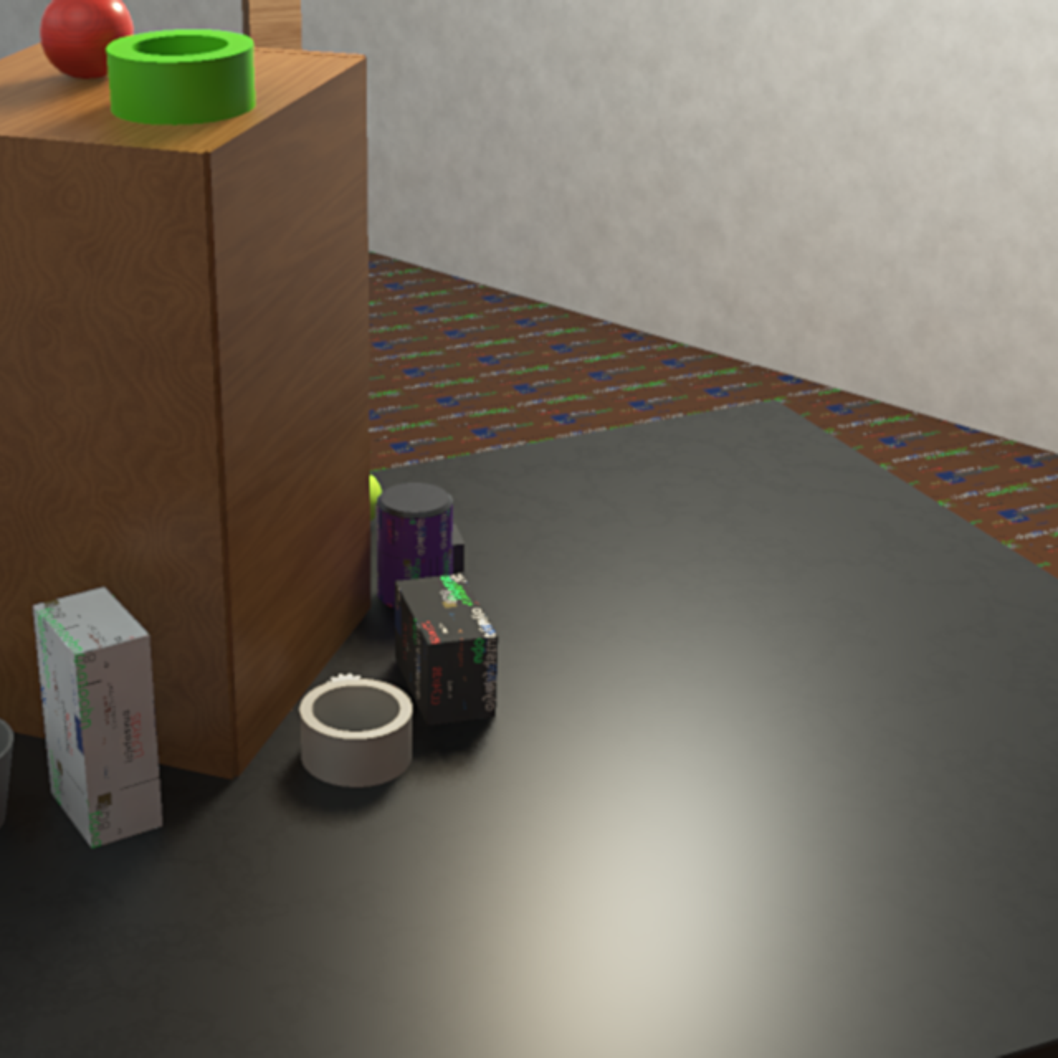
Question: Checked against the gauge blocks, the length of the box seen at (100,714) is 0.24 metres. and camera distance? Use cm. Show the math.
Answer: Actual size ≈ 24.0 cm (as stated)
Endpoints: (88, 592), (112, 840)
Apparent size = √((112 - 88)² + (840 - 592)²) = 249 px
Focal length ≈ 1890 px
Distance = focal length · actual size / apparent size = 1890 · 24.0 / 249 = 182.2 cm
